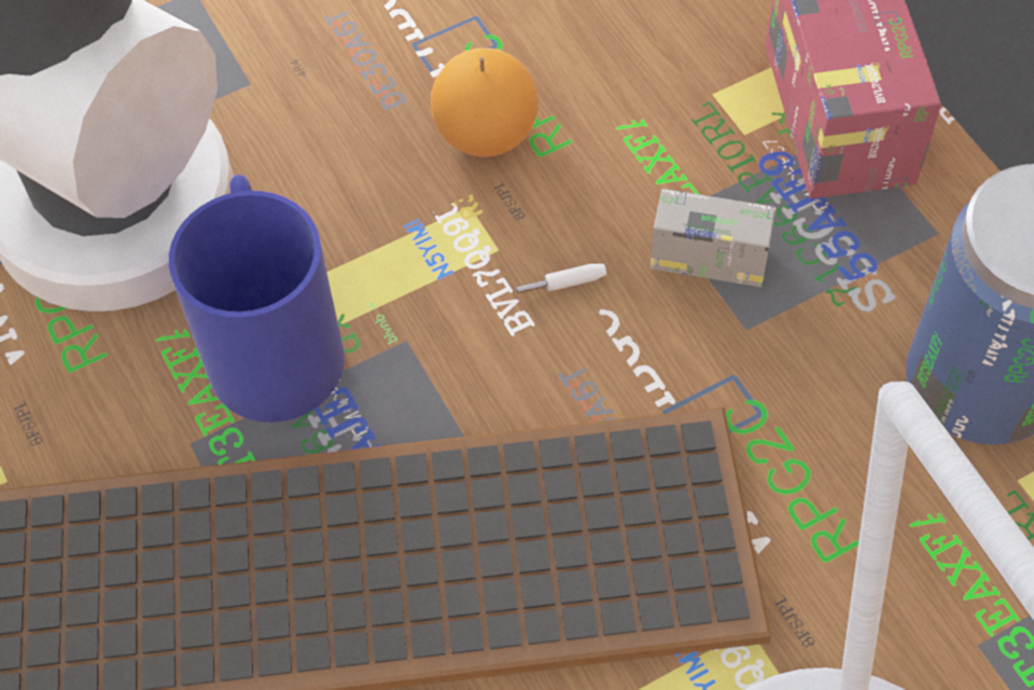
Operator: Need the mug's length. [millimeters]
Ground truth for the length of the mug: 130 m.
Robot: 130 m can't be right. It looks like about 129 mm.
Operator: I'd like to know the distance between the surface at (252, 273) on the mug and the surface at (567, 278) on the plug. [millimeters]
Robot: 175 mm
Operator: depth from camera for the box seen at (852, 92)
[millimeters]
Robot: 914 mm
